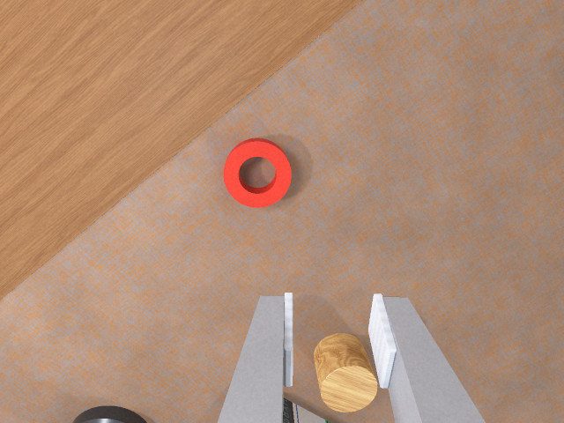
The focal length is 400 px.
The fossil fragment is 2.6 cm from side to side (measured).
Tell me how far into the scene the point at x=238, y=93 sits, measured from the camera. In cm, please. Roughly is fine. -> 108
